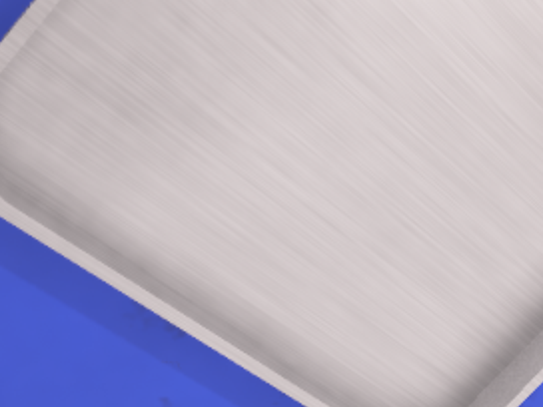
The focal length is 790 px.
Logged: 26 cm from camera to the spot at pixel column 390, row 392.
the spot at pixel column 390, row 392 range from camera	26 cm.
